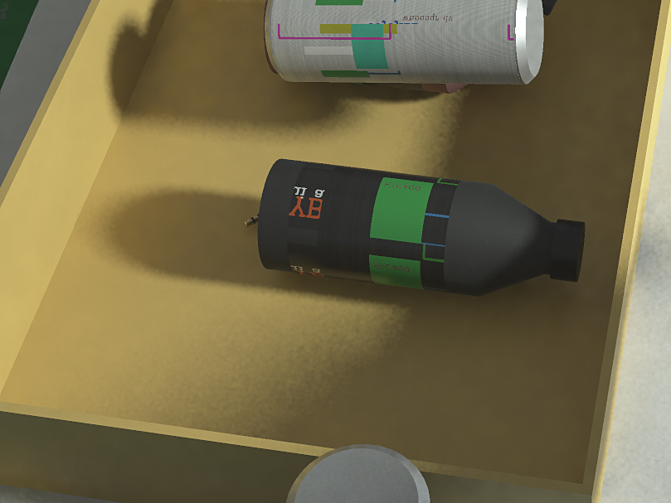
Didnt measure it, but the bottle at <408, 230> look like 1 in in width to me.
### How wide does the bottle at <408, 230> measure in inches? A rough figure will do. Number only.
2

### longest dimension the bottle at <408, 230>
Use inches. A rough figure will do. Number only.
6

